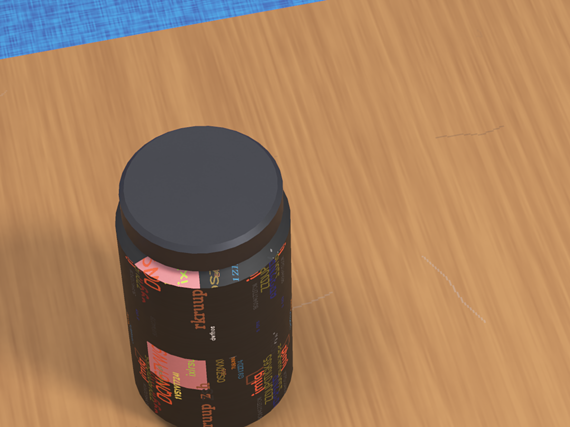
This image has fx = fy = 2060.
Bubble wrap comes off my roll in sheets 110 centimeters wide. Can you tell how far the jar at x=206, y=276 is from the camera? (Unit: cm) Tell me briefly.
Around 76.6 centimeters.

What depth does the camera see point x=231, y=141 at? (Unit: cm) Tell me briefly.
78.5 centimeters, roughly.

